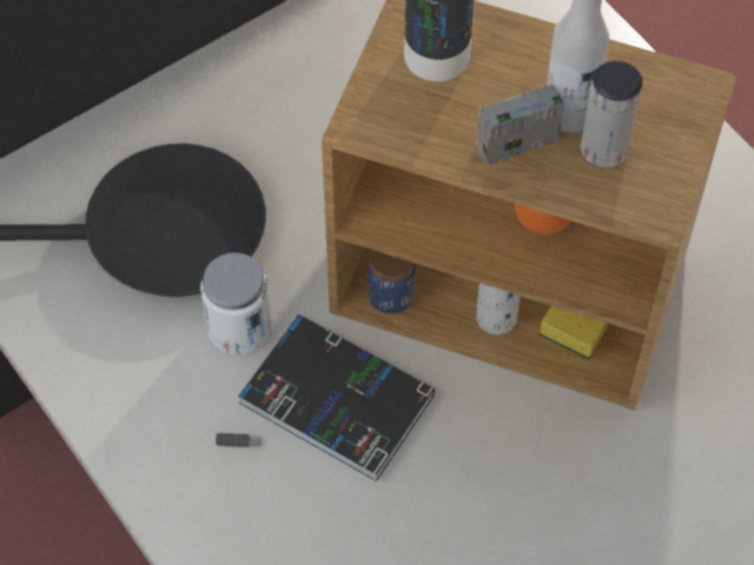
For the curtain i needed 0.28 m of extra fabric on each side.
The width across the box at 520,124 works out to 0.1 m.
